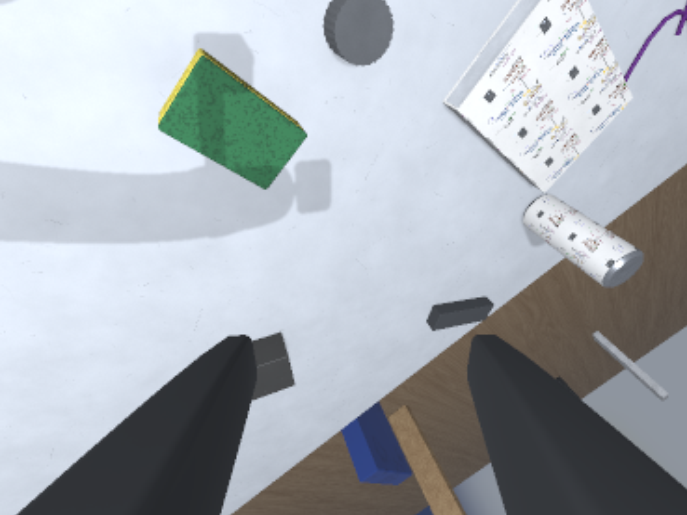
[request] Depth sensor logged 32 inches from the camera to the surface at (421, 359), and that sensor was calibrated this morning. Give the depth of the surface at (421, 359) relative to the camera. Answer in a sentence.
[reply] The surface at (421, 359) is at a depth of 32 inches.
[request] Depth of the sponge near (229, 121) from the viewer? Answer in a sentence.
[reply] Measured from the camera, the sponge near (229, 121) is 12.7 inches away.
